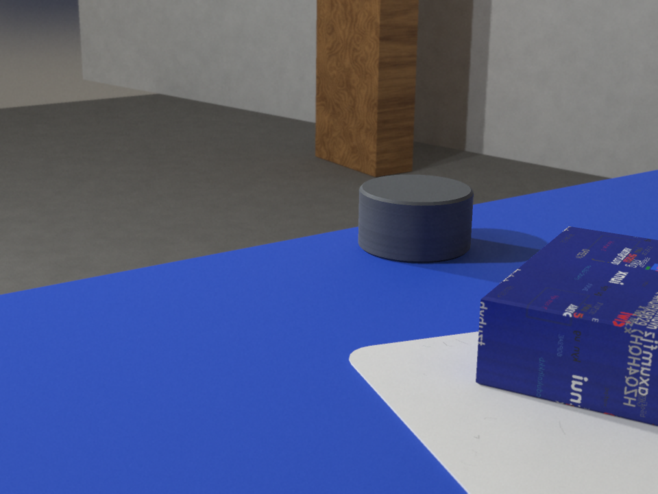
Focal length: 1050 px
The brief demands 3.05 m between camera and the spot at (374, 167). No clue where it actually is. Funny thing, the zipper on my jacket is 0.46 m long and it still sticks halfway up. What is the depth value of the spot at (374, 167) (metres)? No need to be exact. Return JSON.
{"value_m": 3.5}
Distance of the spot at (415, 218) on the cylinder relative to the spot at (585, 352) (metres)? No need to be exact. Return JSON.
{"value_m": 0.13}
